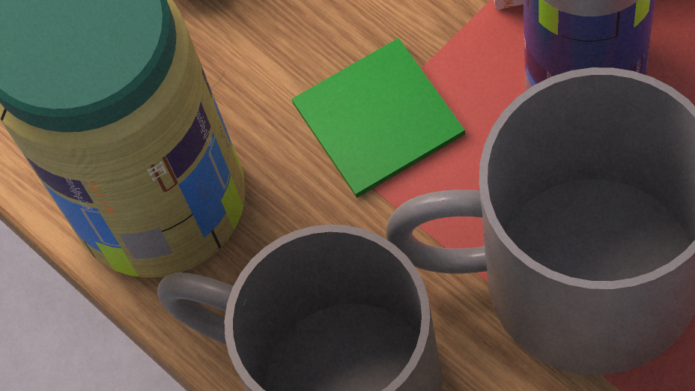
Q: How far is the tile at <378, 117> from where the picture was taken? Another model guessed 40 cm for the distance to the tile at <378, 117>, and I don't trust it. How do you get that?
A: Real size ≈ 5.4 cm
Edges: (323, 148), (432, 85)
Apparent size = √((432 - 323)² + (148 - 85)²) = 126 px
Focal length ≈ 1600 px
Distance = focal length × real size / apparent size = 1600 × 5.4 / 126 = 68.6 cm
